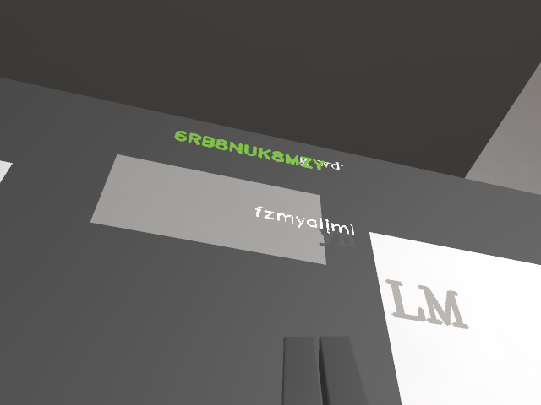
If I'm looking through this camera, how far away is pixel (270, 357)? 261 mm
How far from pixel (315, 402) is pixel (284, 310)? 180 mm
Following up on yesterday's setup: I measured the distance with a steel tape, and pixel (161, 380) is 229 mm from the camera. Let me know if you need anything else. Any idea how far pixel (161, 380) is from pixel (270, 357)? 55 mm
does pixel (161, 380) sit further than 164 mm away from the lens yes
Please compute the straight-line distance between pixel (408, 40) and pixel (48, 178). 447 mm
